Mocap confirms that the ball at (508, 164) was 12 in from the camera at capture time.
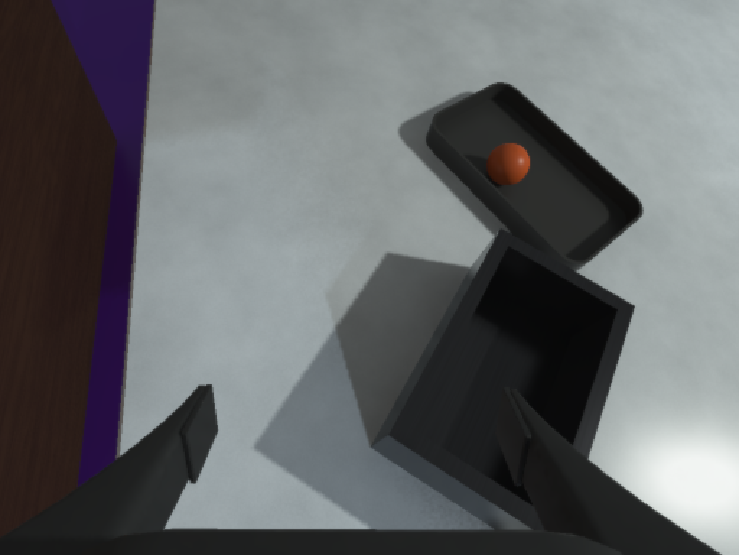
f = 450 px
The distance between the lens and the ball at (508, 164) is 12 in.
